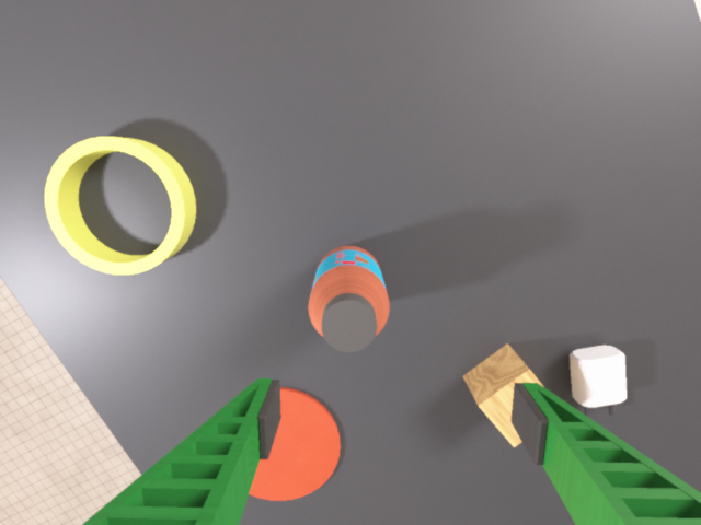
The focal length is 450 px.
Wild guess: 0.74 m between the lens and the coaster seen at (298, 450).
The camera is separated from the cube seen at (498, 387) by 0.318 m.
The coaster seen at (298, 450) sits 0.37 m from the camera.
